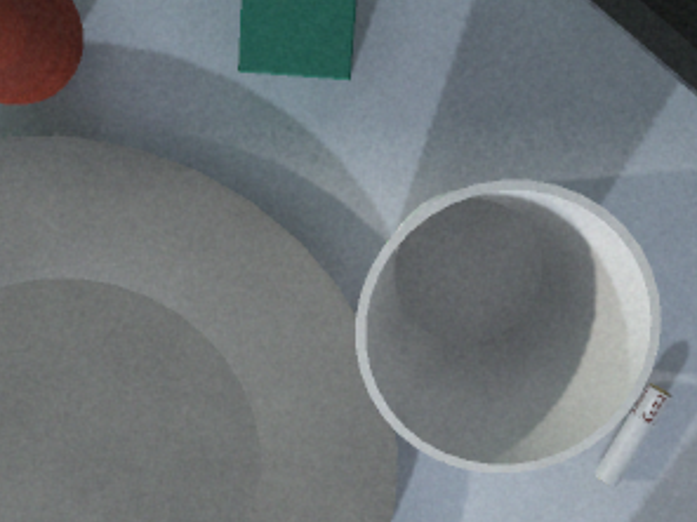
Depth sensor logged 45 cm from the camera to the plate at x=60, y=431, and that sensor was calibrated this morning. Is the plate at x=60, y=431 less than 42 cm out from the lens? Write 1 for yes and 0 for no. 0
